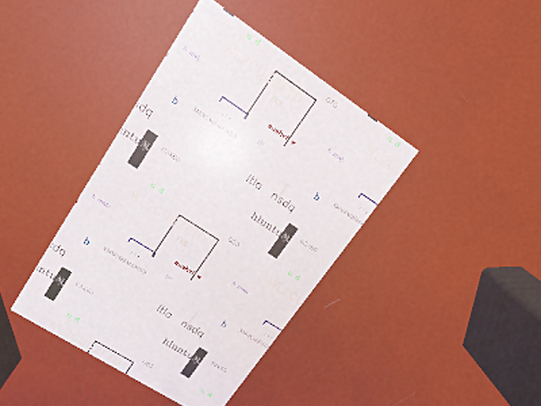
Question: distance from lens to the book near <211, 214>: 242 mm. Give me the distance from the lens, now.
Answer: 242 mm.

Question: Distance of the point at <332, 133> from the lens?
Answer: 240 mm.

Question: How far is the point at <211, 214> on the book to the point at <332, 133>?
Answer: 99 mm.

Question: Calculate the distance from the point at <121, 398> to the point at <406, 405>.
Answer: 233 mm.

